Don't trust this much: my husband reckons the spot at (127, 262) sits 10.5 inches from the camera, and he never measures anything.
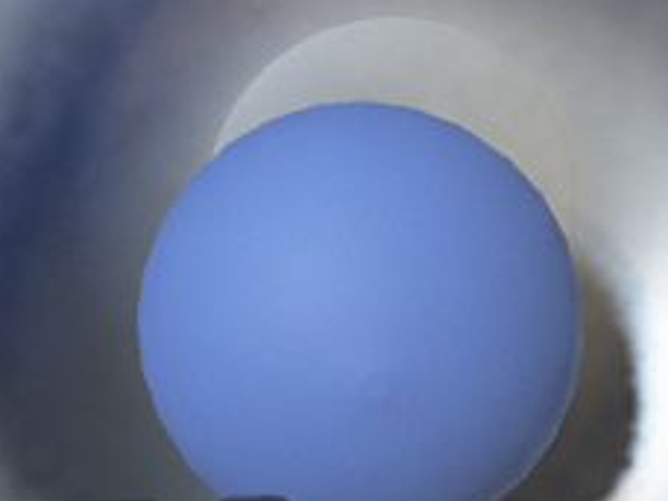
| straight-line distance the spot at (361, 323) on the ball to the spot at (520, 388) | 0.8 inches |
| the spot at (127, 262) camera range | 7.5 inches |
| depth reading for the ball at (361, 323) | 5.3 inches |
